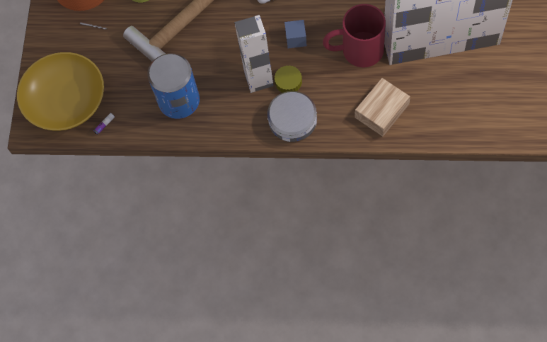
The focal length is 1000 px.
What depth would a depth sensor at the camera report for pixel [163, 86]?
1.67 m
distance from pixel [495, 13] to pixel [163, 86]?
0.57 m
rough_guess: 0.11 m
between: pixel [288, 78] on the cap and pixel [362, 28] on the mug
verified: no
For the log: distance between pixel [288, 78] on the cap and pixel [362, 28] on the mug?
0.17 m
